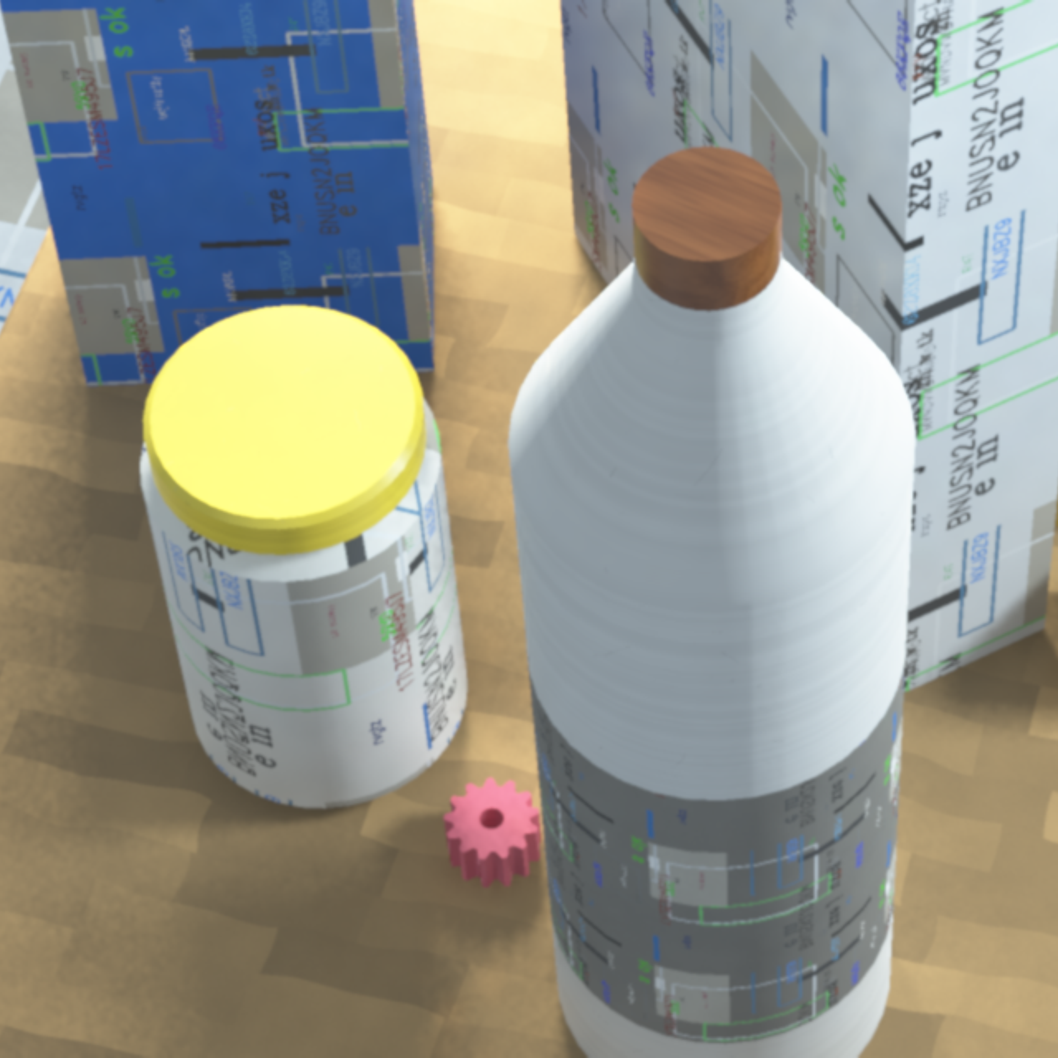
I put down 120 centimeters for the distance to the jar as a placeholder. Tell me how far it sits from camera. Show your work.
Physical size ≈ 7.4 cm
Edges: (161, 573), (450, 540)
Size in the image = sqrt((450 - 161)^2 + (573 - 540)^2) = 291 px
Focal length ≈ 4000 px
Depth = focal length * physical size / size in the image = 4000 * 7.4 / 291 = 101.7 cm
